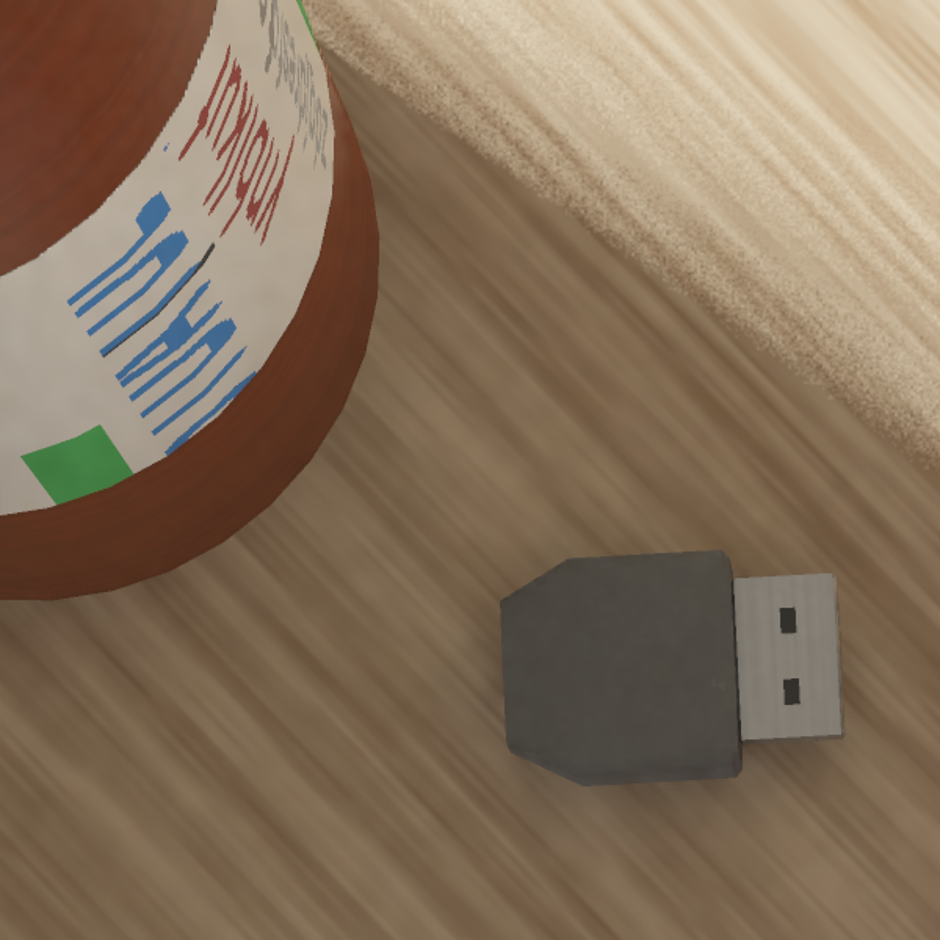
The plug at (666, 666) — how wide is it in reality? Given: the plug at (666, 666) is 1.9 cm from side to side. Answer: 1.9 cm
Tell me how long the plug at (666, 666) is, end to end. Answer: approximately 2.8 cm
